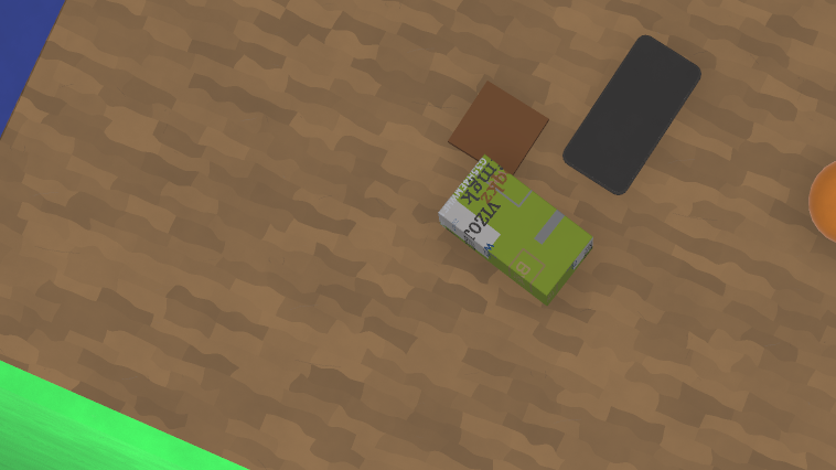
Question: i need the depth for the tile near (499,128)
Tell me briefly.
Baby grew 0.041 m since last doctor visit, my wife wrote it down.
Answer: Around 4.08 m.

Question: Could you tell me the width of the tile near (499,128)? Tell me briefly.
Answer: Just about 0.07 m.

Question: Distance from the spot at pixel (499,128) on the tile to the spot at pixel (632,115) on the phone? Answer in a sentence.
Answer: It comes to 0.13 m.

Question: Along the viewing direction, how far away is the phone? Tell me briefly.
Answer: 4.09 m from the camera.

